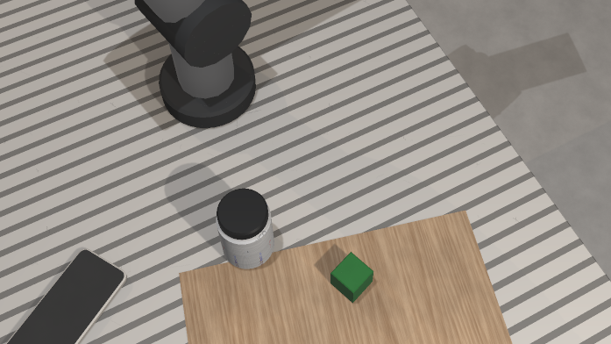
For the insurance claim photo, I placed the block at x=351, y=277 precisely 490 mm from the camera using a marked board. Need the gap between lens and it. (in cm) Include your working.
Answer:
Depth = 49.0 cm (given)
So the depth is 49.0 cm.
